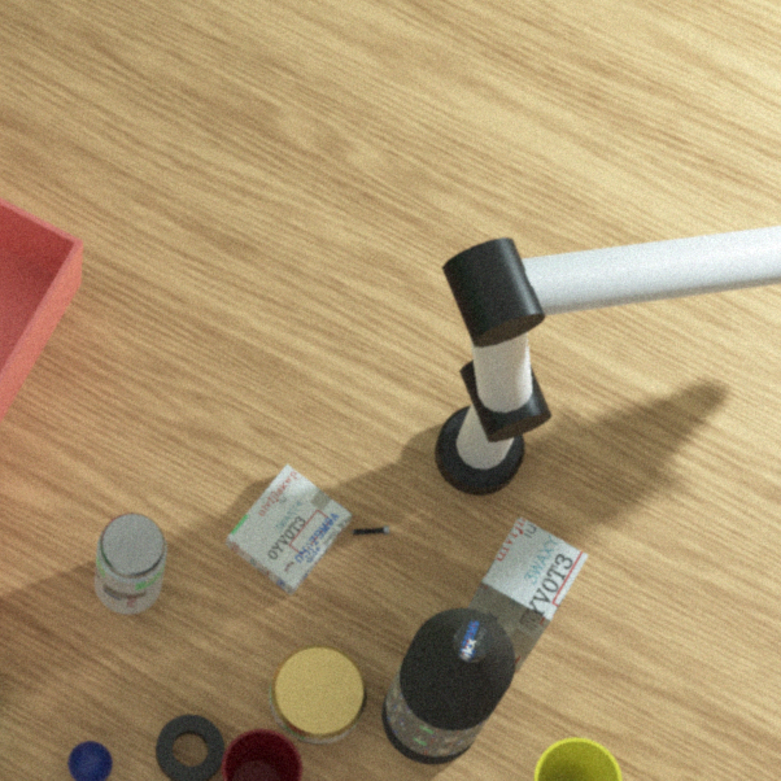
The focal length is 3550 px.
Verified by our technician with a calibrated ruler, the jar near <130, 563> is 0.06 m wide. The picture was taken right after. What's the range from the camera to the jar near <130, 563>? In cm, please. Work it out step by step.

Real size ≈ 6.0 cm, as given
Edges: (96, 557), (164, 569)
Apparent size = √((164 − 96)² + (569 − 557)²) = 69 px
Distance = focal length × real size ÷ apparent size = 3550 × 6.0 ÷ 69 = 308.7 cm
